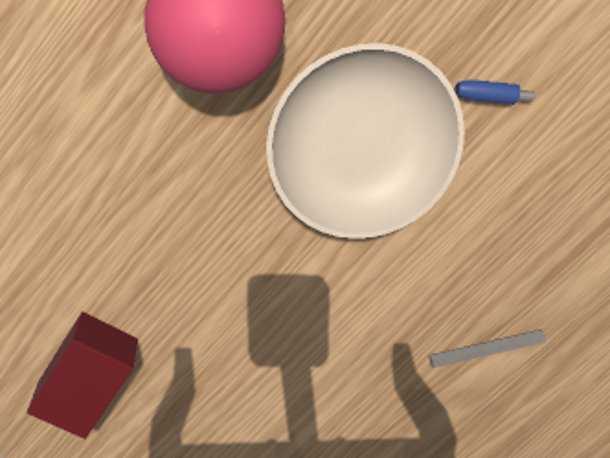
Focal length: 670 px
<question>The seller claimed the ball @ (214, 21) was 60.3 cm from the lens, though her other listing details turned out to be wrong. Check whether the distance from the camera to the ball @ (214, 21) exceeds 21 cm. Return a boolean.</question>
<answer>True</answer>
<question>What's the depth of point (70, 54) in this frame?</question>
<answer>~34.4 cm.</answer>
